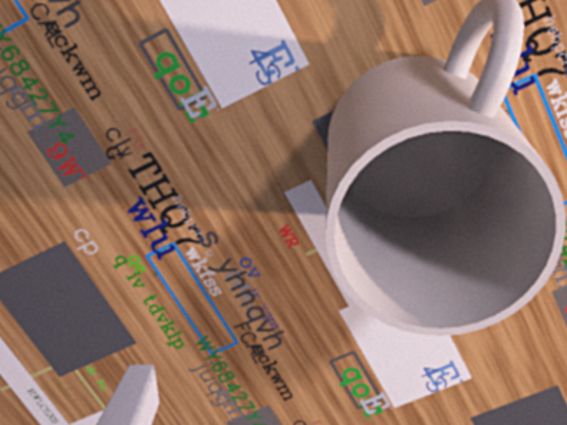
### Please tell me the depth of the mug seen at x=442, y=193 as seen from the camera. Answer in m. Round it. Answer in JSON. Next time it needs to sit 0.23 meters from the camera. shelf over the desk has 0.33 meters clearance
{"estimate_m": 0.33}

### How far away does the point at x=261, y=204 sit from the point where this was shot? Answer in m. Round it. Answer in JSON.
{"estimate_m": 0.34}

